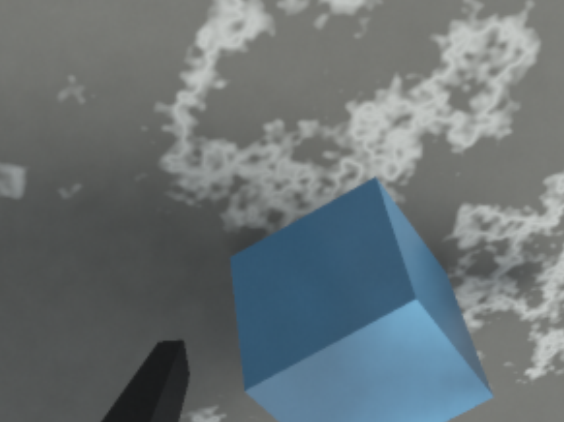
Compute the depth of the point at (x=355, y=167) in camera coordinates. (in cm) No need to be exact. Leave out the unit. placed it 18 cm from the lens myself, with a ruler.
18
